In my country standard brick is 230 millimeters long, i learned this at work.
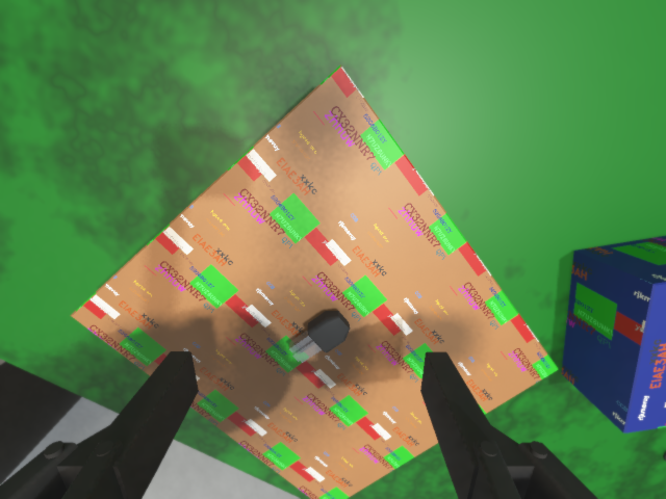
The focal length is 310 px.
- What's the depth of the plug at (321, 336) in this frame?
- 165 millimeters
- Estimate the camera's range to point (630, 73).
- 186 millimeters
